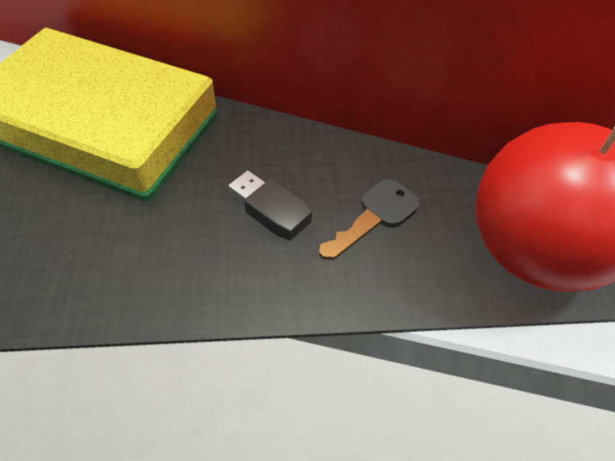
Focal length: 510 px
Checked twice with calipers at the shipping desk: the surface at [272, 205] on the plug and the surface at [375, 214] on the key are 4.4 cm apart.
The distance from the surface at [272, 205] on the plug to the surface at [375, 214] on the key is 4.4 cm.
